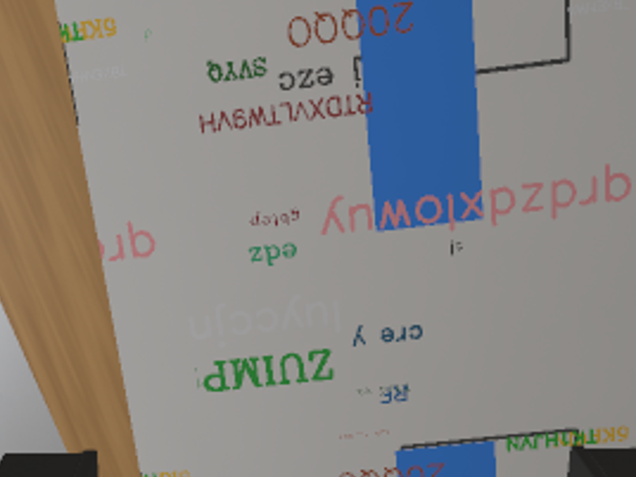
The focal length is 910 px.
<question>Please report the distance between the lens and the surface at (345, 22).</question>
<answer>About 28cm.</answer>
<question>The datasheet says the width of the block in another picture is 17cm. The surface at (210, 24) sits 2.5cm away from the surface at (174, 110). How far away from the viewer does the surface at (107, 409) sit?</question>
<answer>About 27.9cm.</answer>
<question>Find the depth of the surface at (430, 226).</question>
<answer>About 27.1cm.</answer>
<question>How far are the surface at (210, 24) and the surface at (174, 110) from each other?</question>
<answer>2.5cm.</answer>
